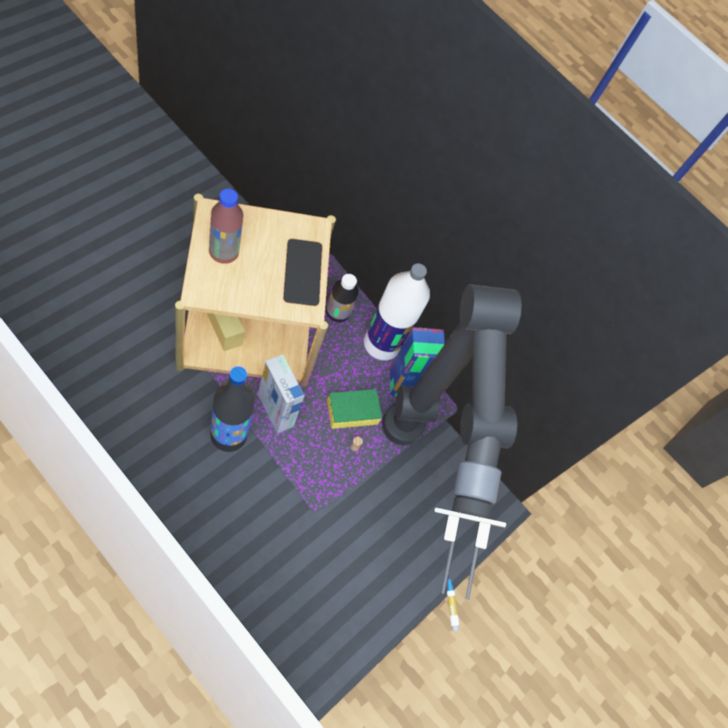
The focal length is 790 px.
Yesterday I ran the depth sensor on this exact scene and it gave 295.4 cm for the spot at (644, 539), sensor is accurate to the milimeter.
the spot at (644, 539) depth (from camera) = 295.4 cm
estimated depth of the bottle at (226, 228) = 165.1 cm
